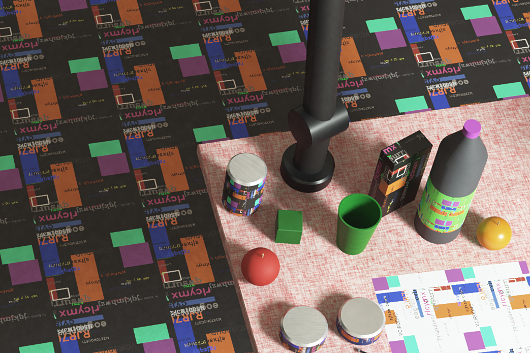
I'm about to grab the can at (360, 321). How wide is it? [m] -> 0.08 m
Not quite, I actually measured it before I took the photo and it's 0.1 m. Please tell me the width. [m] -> 0.1 m
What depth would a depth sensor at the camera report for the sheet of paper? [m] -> 3.59 m
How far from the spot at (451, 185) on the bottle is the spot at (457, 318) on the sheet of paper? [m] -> 0.3 m
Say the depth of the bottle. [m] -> 3.51 m
